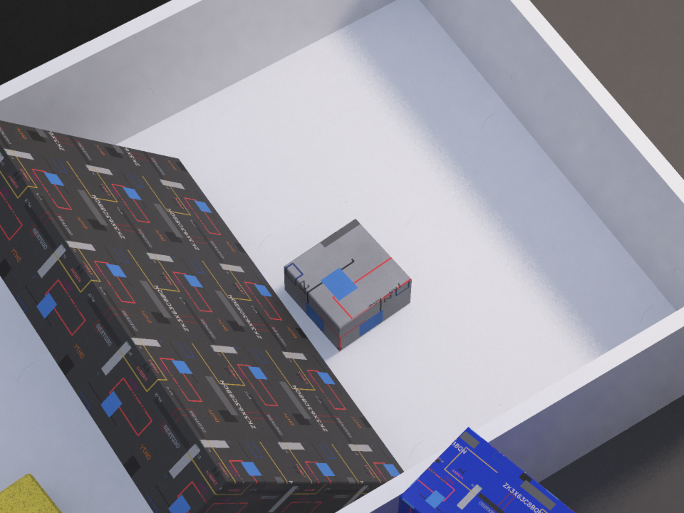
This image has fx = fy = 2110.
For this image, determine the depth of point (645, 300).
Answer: Somewhere near 149 centimetres.
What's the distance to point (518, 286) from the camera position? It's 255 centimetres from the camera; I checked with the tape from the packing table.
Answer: The depth is 255 centimetres.
